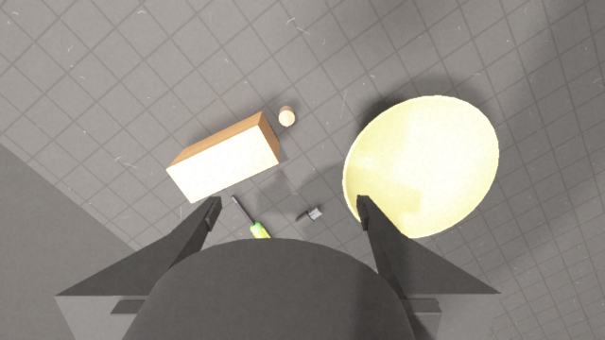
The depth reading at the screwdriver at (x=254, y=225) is 39 cm.
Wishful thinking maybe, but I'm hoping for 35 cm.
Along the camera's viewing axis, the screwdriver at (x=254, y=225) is 39 cm out.
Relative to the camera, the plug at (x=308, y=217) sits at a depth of 39 cm.
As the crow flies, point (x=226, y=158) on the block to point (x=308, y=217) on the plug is 15 cm.
